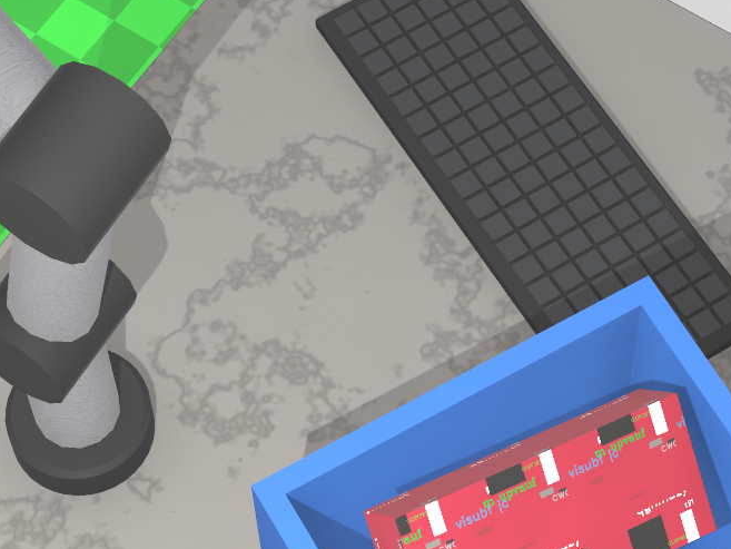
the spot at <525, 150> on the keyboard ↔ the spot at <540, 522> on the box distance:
1.4 ft.
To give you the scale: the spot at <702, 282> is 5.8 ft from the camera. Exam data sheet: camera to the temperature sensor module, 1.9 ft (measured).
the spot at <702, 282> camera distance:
5.8 ft.
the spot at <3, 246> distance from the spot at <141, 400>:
0.6 ft.
